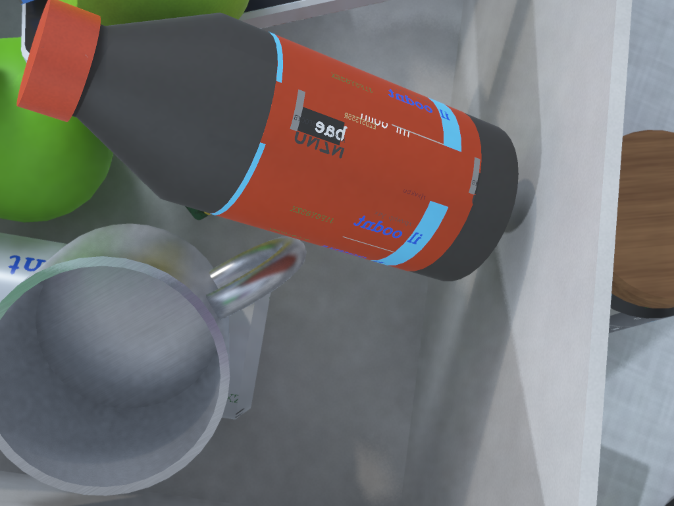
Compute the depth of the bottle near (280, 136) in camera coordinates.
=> approximately 220 millimetres
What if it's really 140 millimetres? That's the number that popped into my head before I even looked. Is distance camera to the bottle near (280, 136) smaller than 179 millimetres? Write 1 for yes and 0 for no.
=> 0
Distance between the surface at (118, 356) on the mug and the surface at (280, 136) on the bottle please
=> approximately 153 millimetres
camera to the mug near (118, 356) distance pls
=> approximately 334 millimetres
